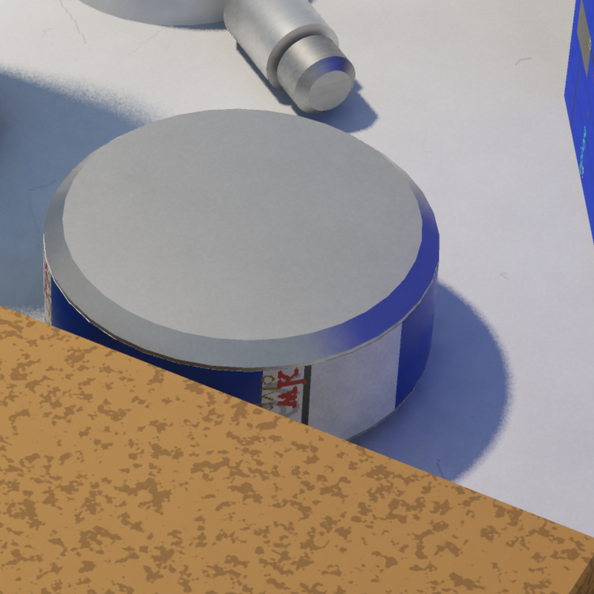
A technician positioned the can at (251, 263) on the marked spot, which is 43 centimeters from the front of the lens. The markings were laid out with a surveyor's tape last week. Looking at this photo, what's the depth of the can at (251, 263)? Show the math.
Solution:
Distance from the camera ≈ 43.0 cm (as stated)
No estimate is needed, so the answer is 43.0 cm.
